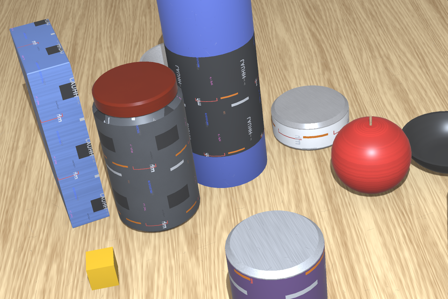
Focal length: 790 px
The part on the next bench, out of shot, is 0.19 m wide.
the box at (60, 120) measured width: 0.041 m
